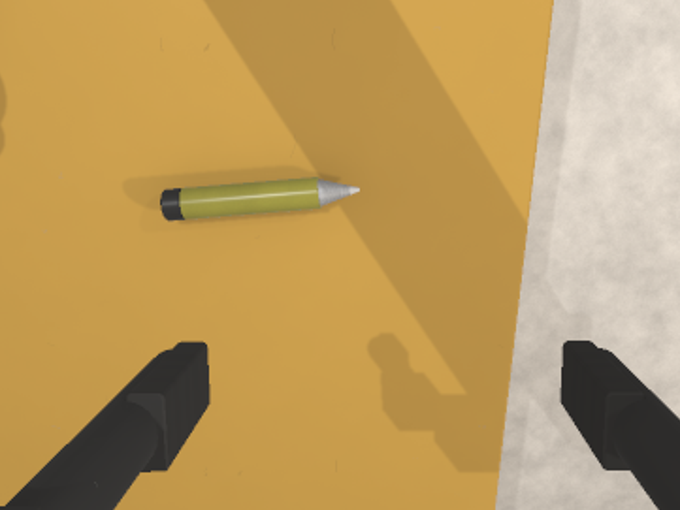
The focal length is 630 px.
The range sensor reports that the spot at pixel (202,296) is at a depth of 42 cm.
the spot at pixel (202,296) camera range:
42 cm.
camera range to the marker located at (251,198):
37 cm.
